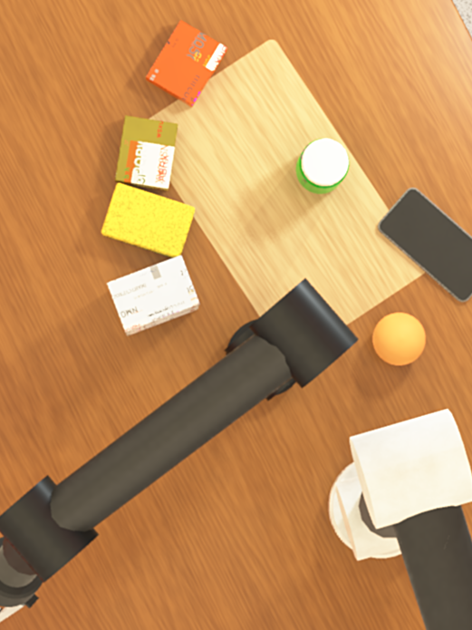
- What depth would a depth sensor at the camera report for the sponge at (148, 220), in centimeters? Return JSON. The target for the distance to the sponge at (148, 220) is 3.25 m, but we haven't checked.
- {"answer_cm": 320}
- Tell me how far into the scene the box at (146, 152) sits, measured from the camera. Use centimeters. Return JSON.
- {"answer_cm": 321}
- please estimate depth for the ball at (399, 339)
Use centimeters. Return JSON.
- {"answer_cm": 317}
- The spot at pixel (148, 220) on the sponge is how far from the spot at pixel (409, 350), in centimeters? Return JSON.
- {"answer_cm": 37}
